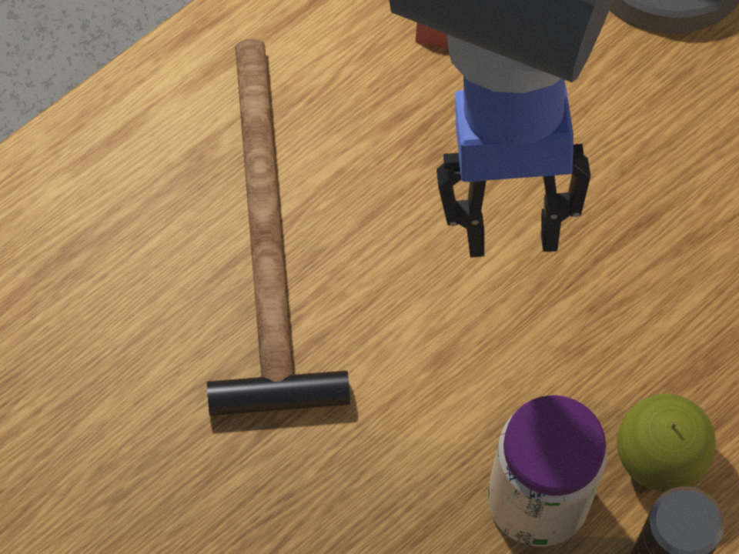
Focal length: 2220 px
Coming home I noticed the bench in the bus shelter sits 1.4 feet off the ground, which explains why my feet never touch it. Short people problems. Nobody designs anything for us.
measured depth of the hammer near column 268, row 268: 5.8 feet
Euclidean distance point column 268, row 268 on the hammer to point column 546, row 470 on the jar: 1 foot
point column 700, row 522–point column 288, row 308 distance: 1.3 feet
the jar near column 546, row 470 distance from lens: 5.2 feet
